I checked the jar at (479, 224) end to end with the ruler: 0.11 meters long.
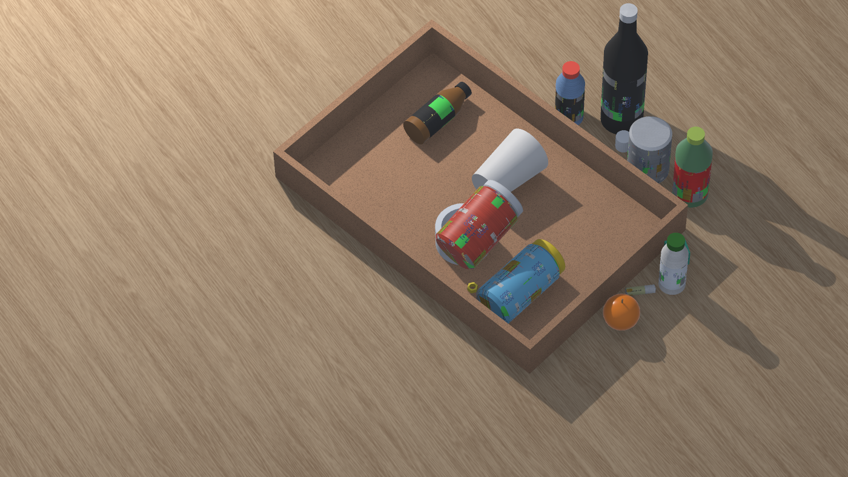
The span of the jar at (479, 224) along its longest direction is 0.11 meters.
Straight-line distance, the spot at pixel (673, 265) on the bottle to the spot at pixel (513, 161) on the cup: 0.26 meters.
